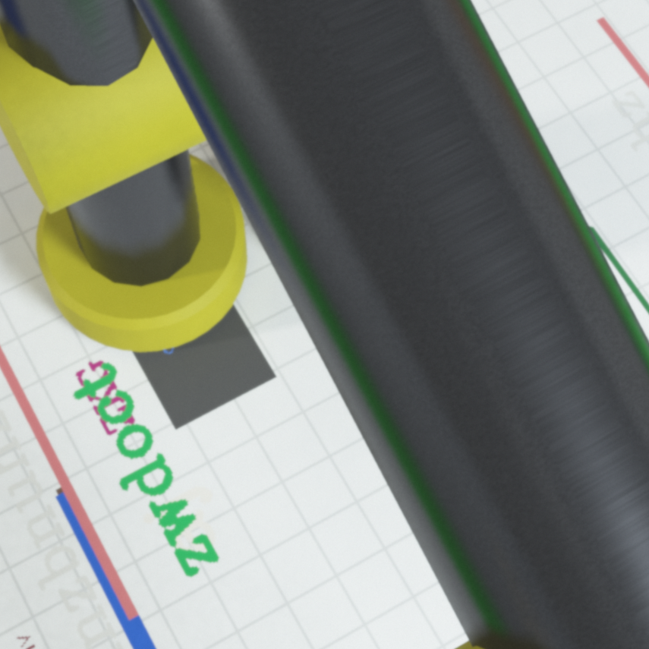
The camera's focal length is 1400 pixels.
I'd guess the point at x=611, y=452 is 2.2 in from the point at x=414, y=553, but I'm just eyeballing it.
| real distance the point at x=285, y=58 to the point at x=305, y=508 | 17.1 in |
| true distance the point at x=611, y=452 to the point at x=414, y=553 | 16.2 in |
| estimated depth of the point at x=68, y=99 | 20.7 in |
